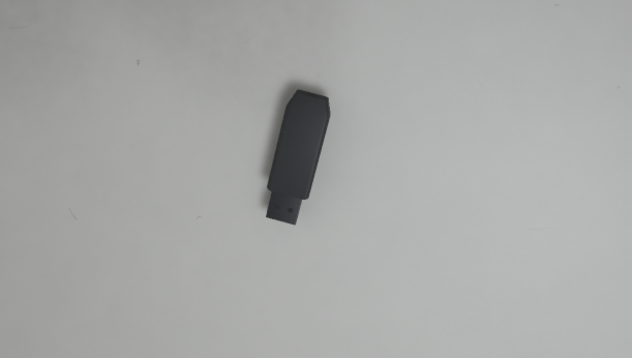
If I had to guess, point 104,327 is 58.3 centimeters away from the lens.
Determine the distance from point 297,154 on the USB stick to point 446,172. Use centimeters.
5.6 centimetres
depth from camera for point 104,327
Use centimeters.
27.1 centimetres
